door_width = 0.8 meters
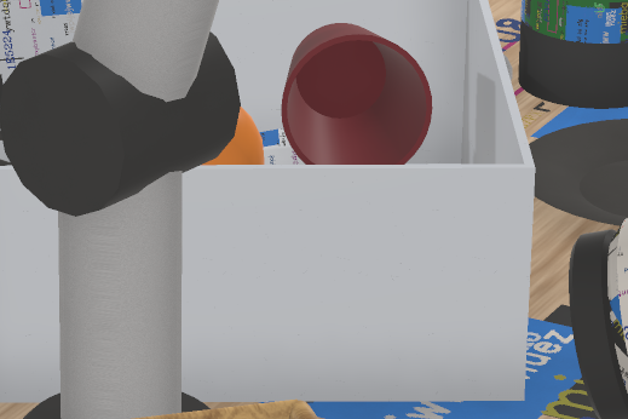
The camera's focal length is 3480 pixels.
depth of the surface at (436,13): 1.91 meters
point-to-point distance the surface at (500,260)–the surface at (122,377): 0.21 meters
